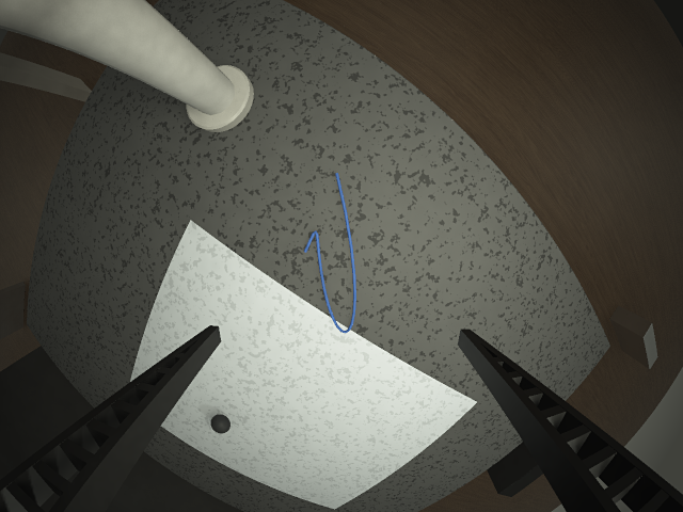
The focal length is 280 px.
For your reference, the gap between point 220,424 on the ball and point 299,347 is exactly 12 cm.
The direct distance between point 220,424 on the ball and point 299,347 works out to 12 cm.
